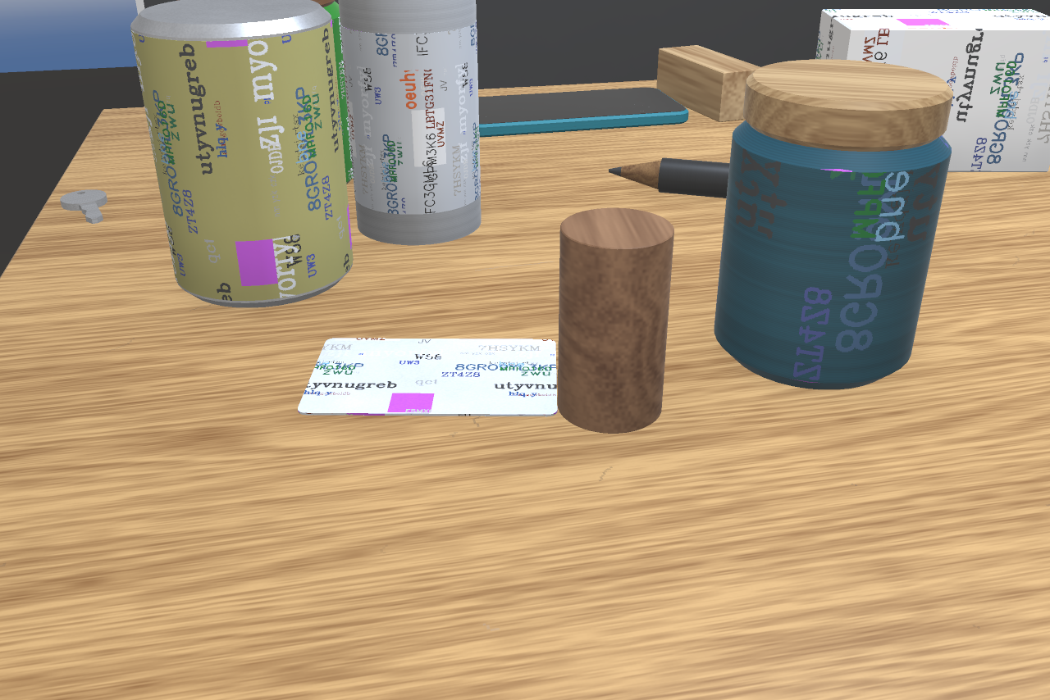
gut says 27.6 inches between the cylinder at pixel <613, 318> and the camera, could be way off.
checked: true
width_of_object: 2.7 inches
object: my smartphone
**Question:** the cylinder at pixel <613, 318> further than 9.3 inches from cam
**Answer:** Yes

